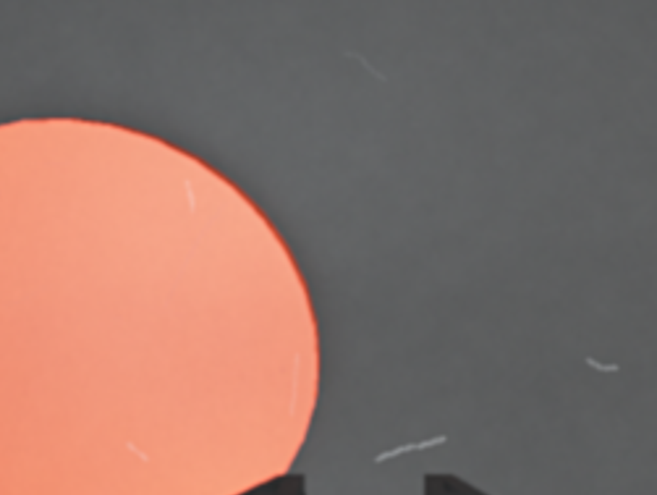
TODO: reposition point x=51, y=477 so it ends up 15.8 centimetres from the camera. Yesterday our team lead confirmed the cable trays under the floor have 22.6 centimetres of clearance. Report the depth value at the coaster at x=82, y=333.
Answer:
17.5 centimetres
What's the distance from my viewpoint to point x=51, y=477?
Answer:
18.6 centimetres
